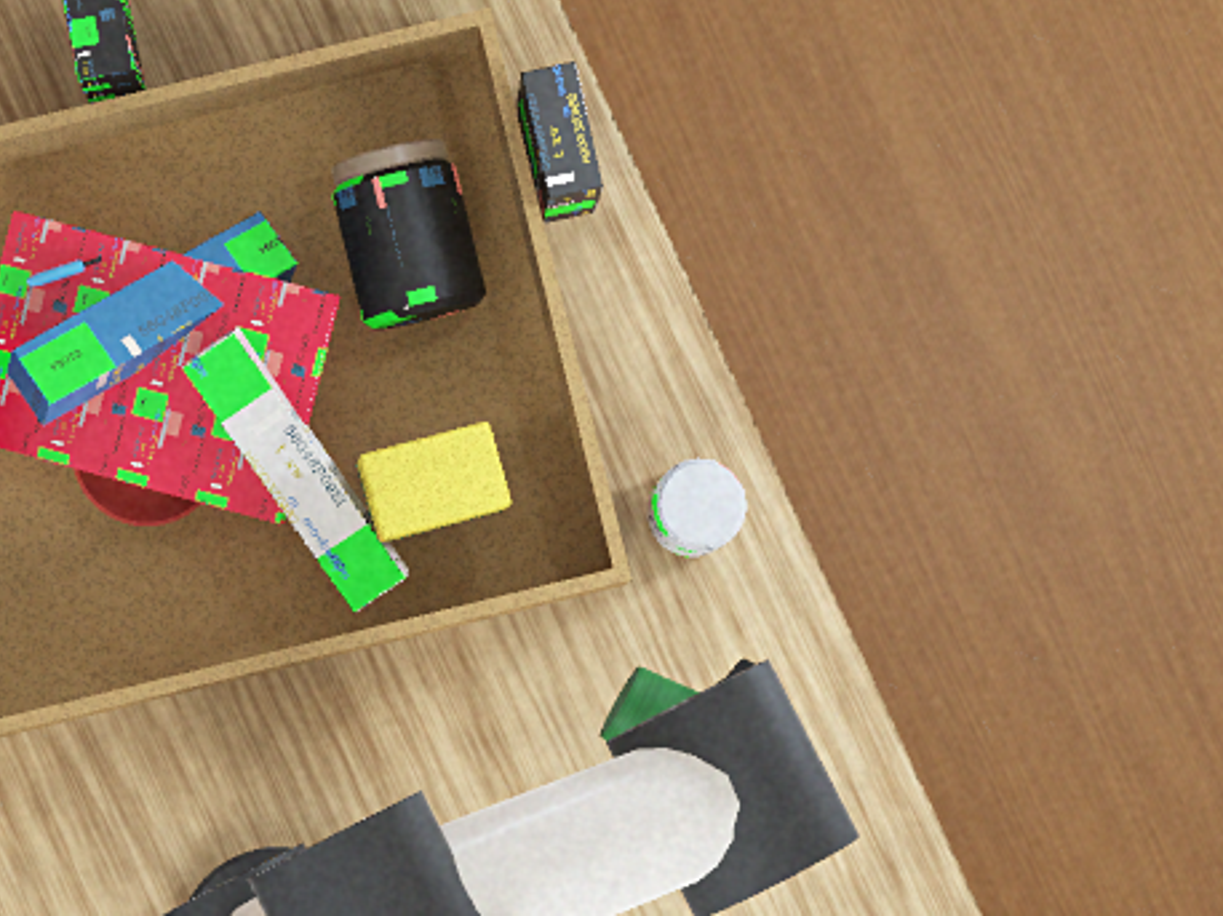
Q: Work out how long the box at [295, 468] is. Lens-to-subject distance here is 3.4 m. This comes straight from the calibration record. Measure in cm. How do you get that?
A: Depth ≈ 340.0 cm (as stated)
Endpoints: (209, 346), (381, 590)
Size in the image = √((381 - 209)² + (590 - 346)²) = 299 px
Focal length ≈ 4990 px
Real size = depth · size in the image / focal length = 340.0 · 299 / 4990 = 20.4 cm
